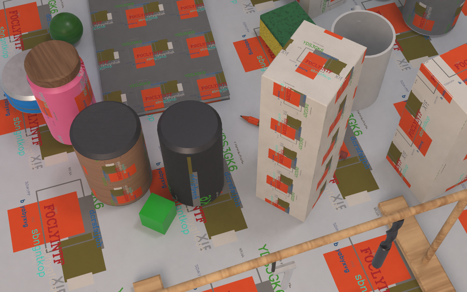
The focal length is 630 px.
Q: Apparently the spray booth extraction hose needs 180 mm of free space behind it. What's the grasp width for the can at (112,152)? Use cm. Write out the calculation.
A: Distance from the camera ~ 66.3 cm
Opposite edges: (81, 166), (144, 140)
Apparent size = sqrt((144 - 81)**2 + (166 - 140)**2) = 68 px
True size = distance from the camera * apparent size / focal length = 66.3 * 68 / 630 = 7.2 cm
